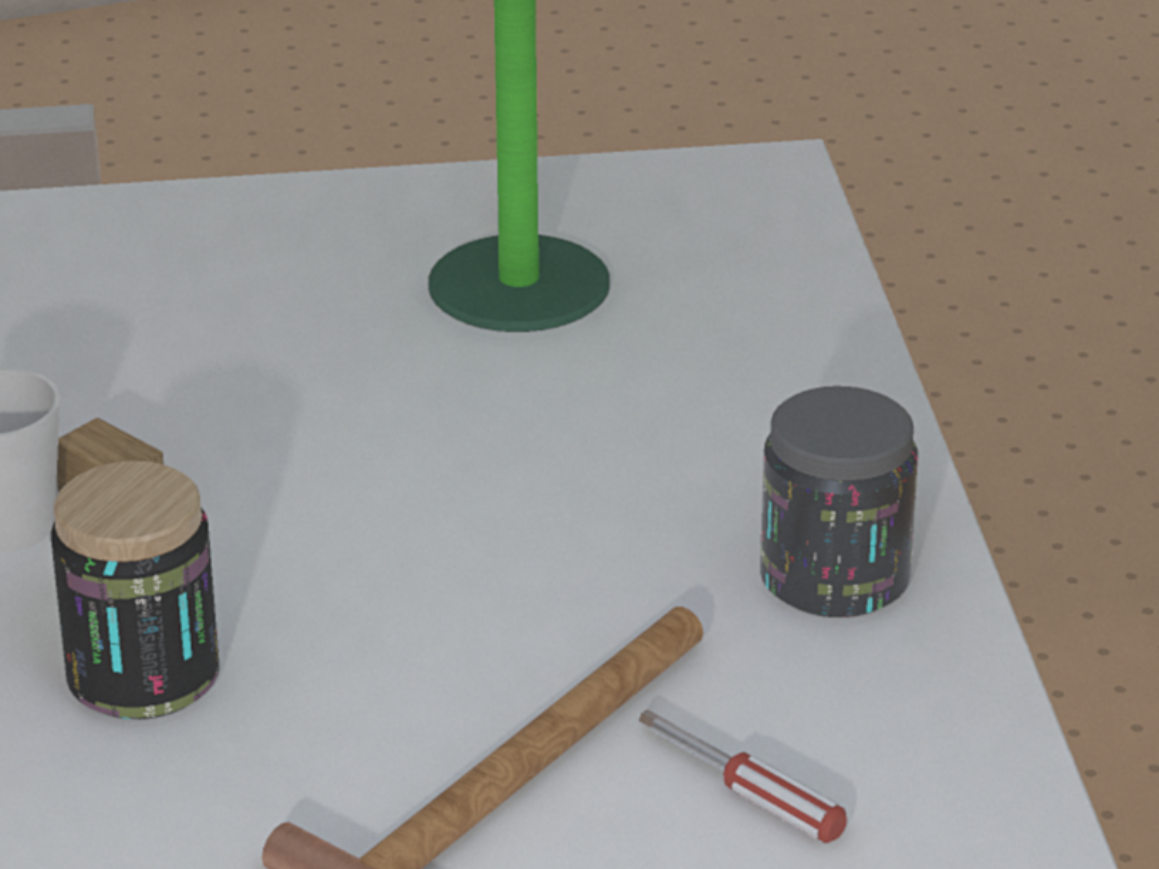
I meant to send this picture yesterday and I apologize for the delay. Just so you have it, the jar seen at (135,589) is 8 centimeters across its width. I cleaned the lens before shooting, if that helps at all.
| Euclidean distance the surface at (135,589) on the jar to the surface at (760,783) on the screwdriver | 33 centimeters. |
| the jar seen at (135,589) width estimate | 8 centimeters. |
